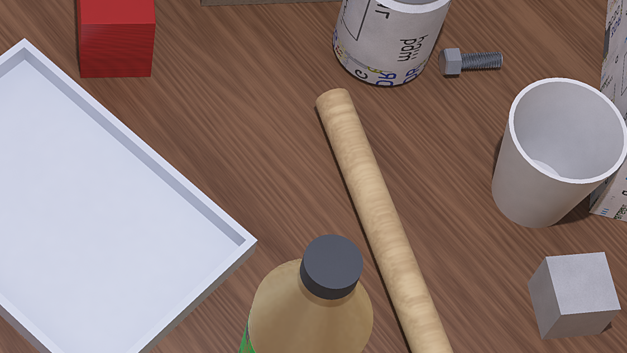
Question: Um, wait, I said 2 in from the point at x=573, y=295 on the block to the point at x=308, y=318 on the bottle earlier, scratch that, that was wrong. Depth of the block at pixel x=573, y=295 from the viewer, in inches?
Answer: 34.6 in

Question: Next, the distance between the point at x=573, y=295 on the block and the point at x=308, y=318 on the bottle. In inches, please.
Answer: 9.9 in

